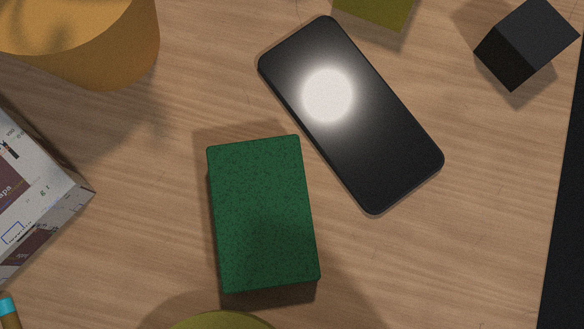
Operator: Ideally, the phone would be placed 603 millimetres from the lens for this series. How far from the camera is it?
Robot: 376 millimetres from the camera.
